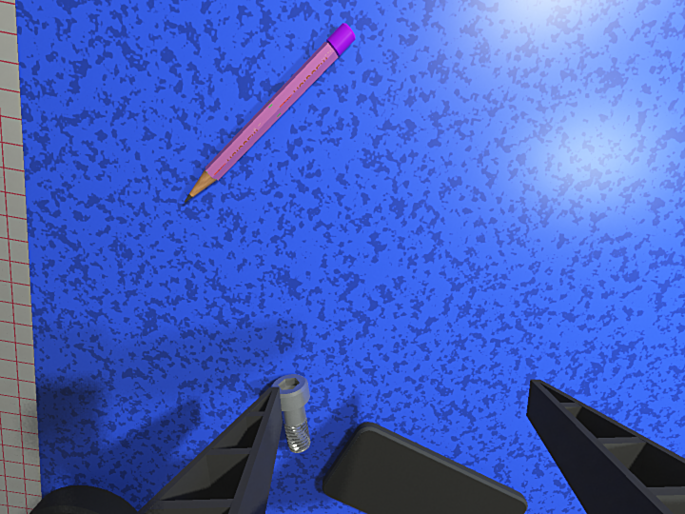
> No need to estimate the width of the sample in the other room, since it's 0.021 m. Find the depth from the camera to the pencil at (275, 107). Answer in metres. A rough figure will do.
0.2 m
